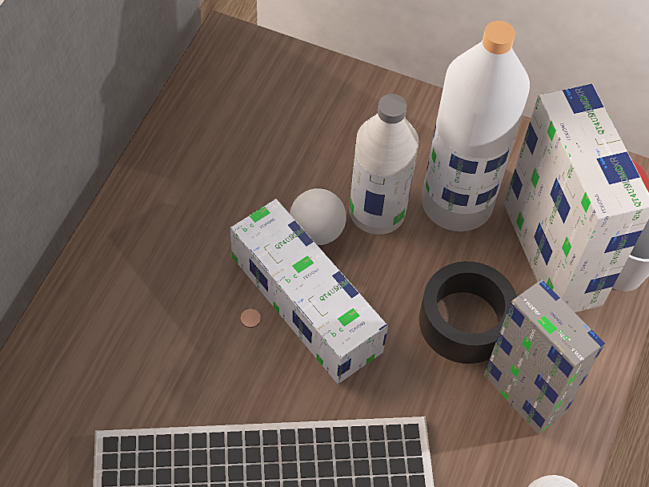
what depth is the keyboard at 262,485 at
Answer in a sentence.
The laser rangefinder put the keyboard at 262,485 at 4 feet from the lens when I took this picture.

The camera sees the keyboard at 262,485 at a depth of 4 feet.

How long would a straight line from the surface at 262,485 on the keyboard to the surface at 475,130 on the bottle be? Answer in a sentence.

The straight-line distance between the surface at 262,485 on the keyboard and the surface at 475,130 on the bottle is 1.4 feet.

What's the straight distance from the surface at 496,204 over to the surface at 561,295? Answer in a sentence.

The Euclidean distance from the surface at 496,204 to the surface at 561,295 measures 0.5 feet.

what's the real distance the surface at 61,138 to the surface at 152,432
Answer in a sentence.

A straight line from the surface at 61,138 to the surface at 152,432 would be 1.1 feet long.

